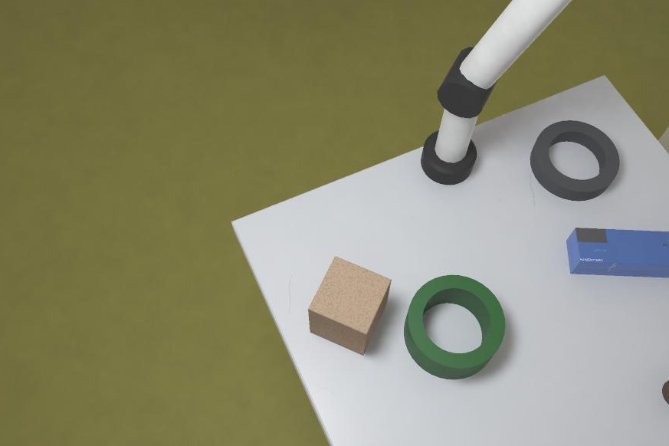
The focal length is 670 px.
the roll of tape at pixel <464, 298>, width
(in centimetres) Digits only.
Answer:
10.6
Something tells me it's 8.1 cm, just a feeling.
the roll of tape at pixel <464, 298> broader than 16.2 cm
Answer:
No.
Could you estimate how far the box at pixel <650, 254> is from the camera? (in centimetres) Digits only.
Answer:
80.8
